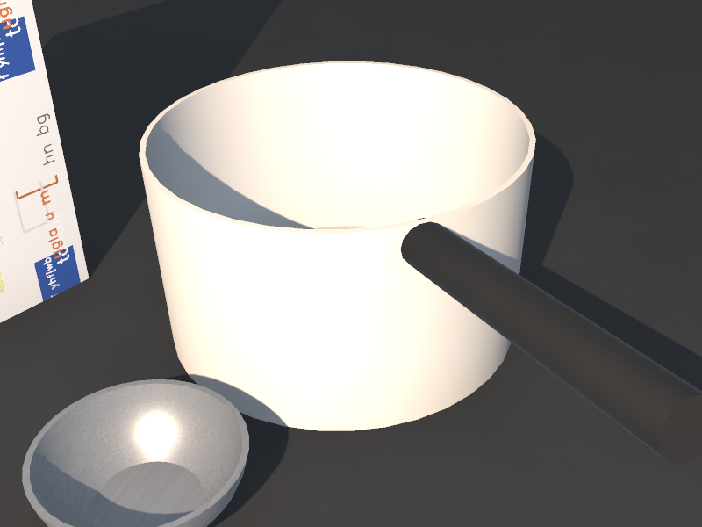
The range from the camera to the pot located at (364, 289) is 41.7 centimetres.
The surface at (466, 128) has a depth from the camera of 55 centimetres.
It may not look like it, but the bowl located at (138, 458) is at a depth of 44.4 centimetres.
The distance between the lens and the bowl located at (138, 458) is 44.4 centimetres.
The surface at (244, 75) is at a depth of 55.1 centimetres.
